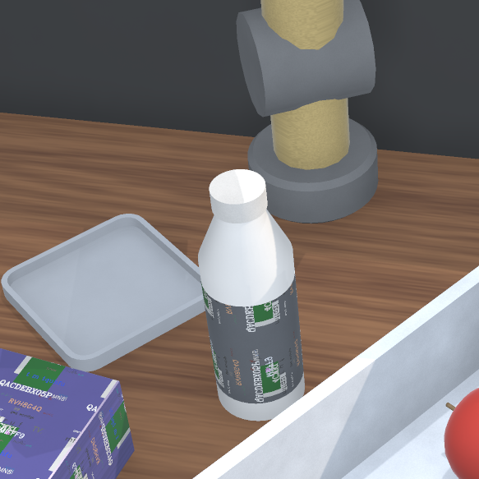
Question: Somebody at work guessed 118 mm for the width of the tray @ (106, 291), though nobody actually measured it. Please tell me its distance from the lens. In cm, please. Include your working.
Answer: Real size: about 11.0 cm
Opposite edges: (34, 328), (183, 254)
Apparent size = sqrt((183 - 34)^2 + (328 - 254)^2) = 166 px
Focal length: about 1420 px
Depth = focal length * real size / apparent size = 1420 * 11.0 / 166 = 94.1 cm
